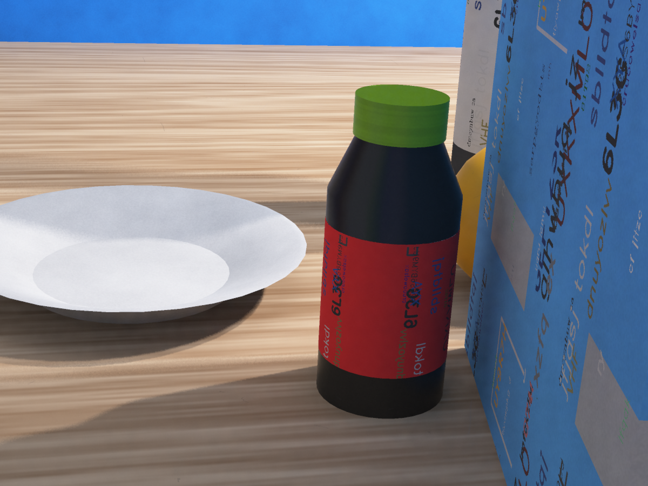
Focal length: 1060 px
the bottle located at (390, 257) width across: 4.3 cm.
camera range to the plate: 46.9 cm.
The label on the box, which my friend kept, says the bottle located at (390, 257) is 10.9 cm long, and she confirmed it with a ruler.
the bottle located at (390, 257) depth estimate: 33 cm.
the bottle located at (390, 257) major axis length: 10.9 cm.
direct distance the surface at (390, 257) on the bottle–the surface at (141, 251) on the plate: 17.1 cm.
